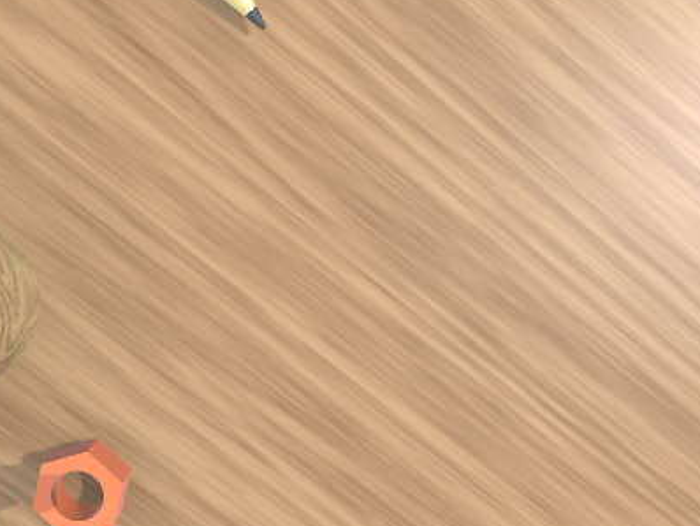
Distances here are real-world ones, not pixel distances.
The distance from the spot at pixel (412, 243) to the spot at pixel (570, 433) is 6.1 cm.
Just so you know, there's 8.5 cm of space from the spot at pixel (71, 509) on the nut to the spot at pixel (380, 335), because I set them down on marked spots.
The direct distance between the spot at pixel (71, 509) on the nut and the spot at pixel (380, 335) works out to 8.5 cm.
